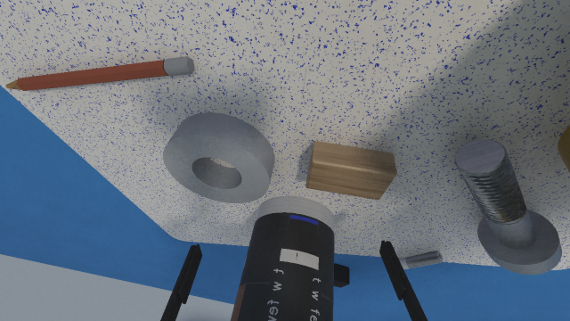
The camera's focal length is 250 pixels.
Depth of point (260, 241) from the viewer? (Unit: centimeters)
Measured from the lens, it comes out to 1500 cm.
I think there's been a mix-up: it looks like 18 cm, not 1500 cm.
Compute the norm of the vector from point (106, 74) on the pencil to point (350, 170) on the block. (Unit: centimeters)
About 14 cm.
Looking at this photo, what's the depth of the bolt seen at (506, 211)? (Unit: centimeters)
About 13 cm.
